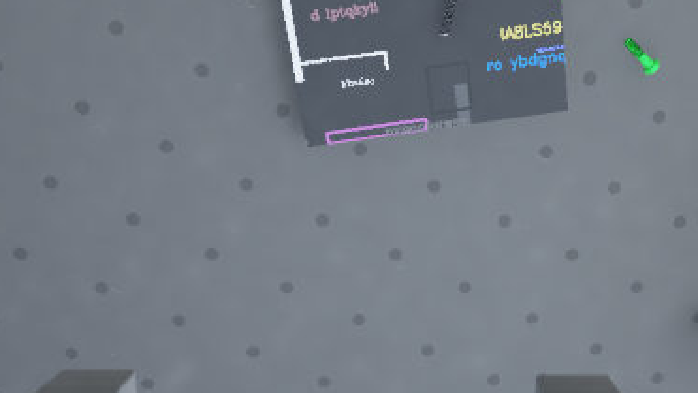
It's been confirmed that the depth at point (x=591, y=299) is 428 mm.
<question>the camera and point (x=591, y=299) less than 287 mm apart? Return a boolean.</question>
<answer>False</answer>
